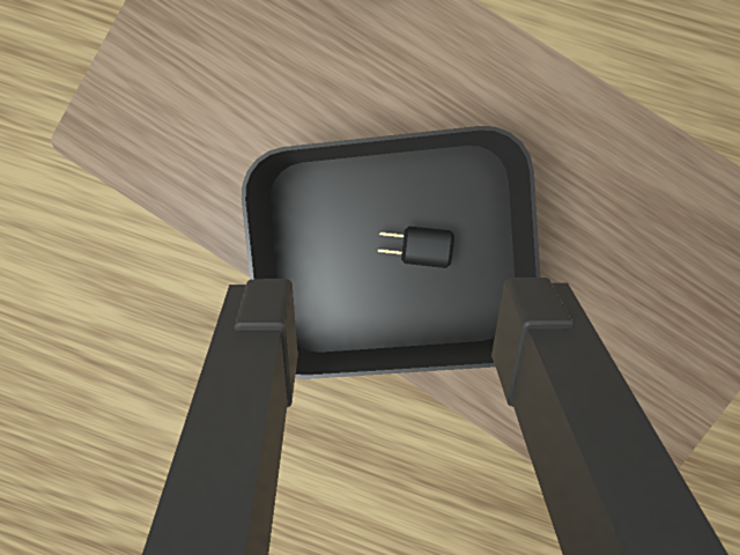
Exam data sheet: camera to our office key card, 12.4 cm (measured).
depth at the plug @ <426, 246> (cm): 41.3
